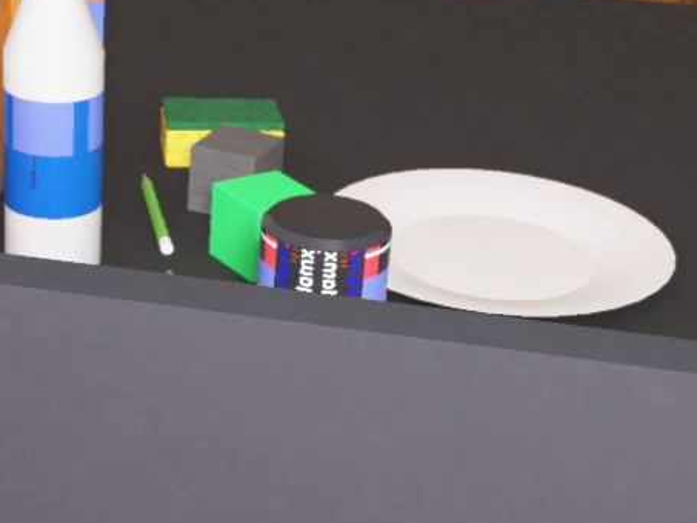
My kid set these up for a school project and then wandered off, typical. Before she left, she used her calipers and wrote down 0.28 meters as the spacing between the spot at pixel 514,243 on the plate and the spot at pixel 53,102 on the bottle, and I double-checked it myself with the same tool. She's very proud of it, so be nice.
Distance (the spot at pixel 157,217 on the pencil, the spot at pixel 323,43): 0.38 meters
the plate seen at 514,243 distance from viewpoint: 0.95 meters
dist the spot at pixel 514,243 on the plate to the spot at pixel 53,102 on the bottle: 0.28 meters
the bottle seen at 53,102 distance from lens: 0.83 meters
